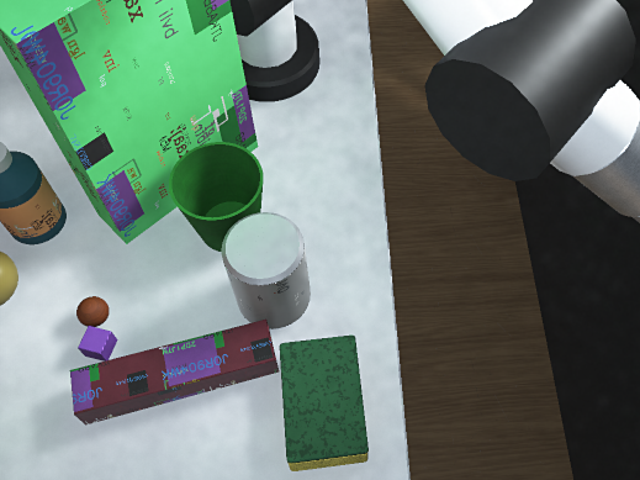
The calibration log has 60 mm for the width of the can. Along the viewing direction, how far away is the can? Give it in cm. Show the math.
Real size = 6.0 cm, as given
Edge pixels: (231, 282), (305, 258)
Size in the image = √((305 − 231)² + (282 − 258)²) = 78 px
Focal length ≈ 760 px
Depth = focal length × real size ÷ size in the image = 760 × 6.0 ÷ 78 = 58.5 cm
